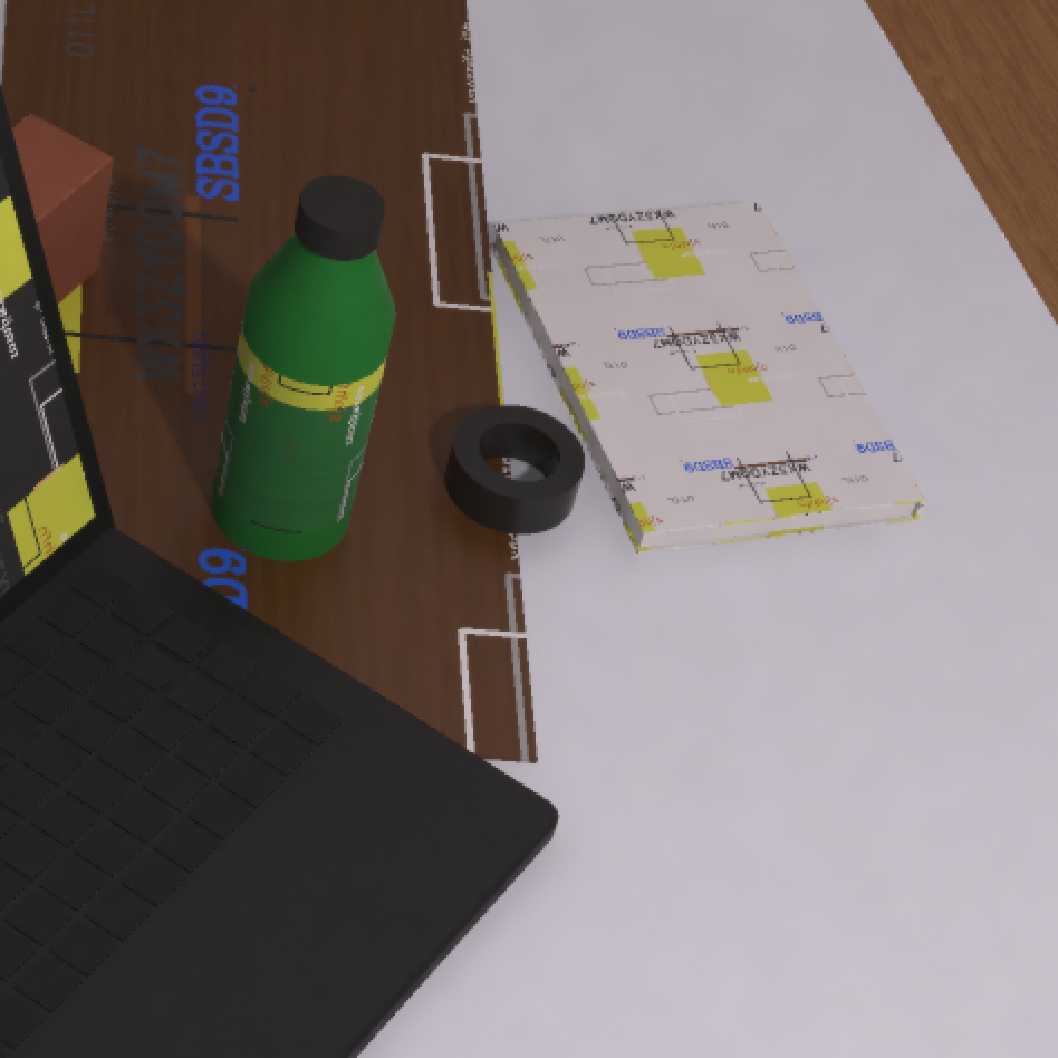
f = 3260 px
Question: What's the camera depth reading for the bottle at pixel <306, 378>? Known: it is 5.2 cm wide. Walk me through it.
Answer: Real span ≈ 5.2 cm (given)
Edge pixels: (238, 353), (380, 382)
Span in the image = √((380 - 238)² + (382 - 353)²) = 145 px
Distance from the camera = focal length · real span / span in the image = 3260 · 5.2 / 145 = 116.9 cm
